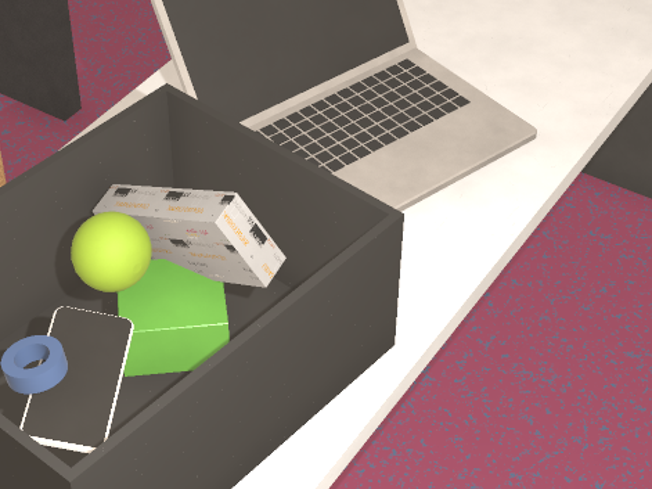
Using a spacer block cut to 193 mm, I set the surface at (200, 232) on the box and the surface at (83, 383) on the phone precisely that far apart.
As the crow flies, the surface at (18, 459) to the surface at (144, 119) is 478 mm.
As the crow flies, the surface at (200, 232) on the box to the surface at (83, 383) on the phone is 193 mm.
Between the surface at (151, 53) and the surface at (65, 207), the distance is 1788 mm.
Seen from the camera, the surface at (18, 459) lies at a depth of 1202 mm.
